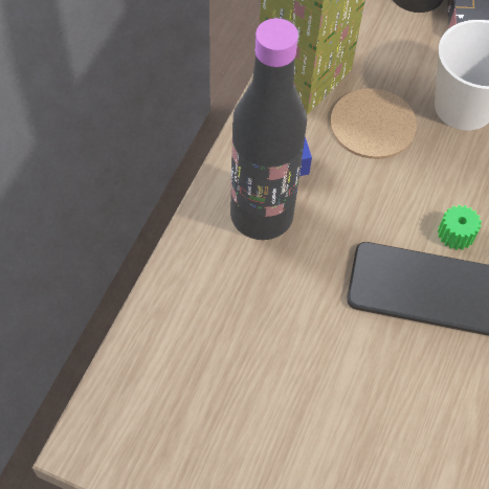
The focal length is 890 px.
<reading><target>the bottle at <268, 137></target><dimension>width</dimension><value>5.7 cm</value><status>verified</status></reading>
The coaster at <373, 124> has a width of 8.3 cm.
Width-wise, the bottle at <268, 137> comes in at 5.7 cm.
